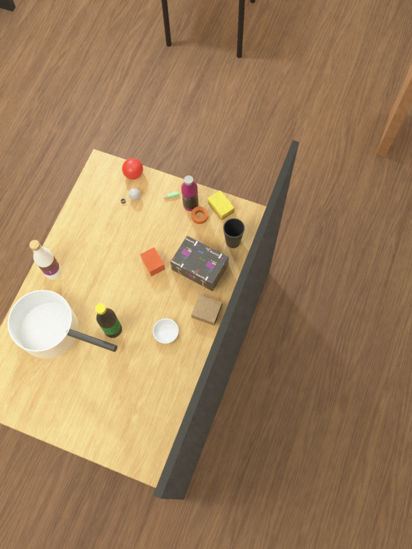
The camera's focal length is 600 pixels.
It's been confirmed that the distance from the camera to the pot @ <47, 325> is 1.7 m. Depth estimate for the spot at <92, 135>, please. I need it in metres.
2.56 m.
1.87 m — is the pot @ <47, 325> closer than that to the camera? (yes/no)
Yes.
